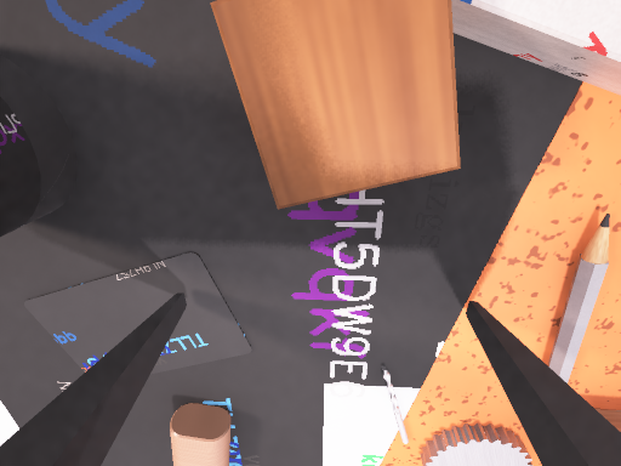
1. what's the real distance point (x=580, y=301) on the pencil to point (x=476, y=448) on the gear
About 3.5 in.
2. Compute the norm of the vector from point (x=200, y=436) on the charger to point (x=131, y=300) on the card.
Approximately 2.8 in.
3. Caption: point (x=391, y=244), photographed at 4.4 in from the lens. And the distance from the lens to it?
You said it's 4.4 in.
